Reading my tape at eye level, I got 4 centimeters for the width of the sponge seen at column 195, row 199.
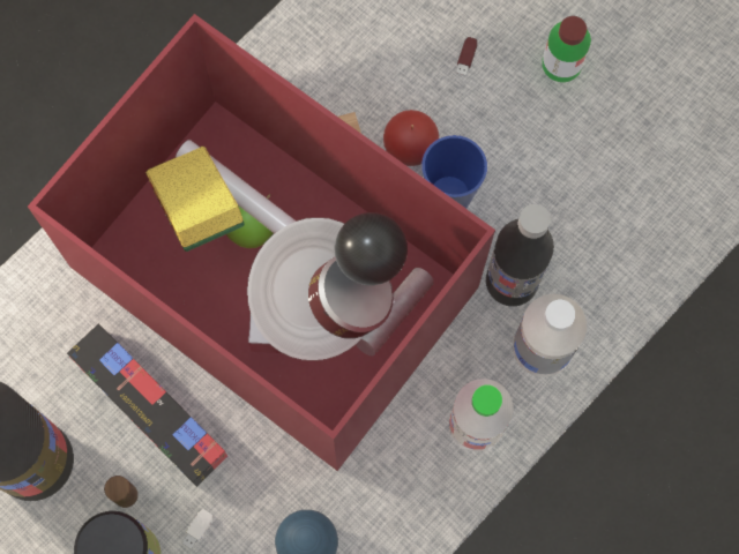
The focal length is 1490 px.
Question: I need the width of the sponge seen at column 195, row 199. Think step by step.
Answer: True size ≈ 4.0 cm (from the question)
No estimate is needed, so the answer is 4.0 cm.
